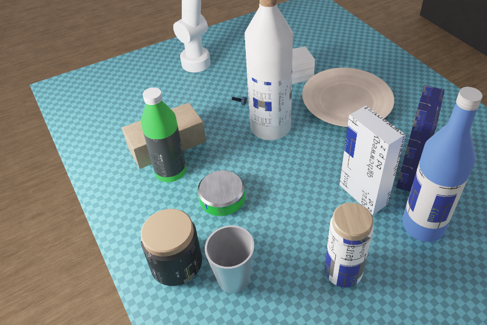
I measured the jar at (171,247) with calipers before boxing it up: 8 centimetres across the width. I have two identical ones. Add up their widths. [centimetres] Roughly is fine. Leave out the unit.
16
